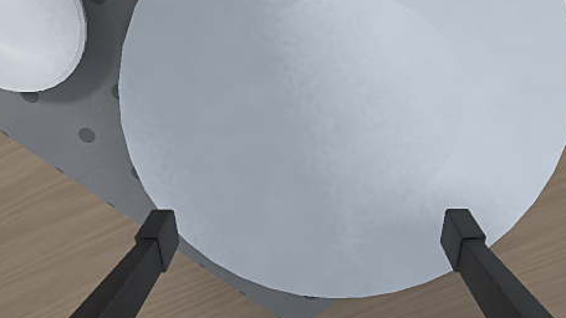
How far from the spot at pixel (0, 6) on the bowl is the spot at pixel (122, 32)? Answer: Close to 2.6 inches.
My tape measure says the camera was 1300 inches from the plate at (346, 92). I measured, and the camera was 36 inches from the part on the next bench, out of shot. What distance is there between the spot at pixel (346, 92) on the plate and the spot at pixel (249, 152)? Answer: Roughly 2.9 inches.
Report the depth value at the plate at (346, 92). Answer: 1300 inches can't be right. It looks like about 9 inches.
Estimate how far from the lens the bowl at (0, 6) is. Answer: About 8.6 inches.
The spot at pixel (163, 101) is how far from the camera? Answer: 8.9 inches from the camera.
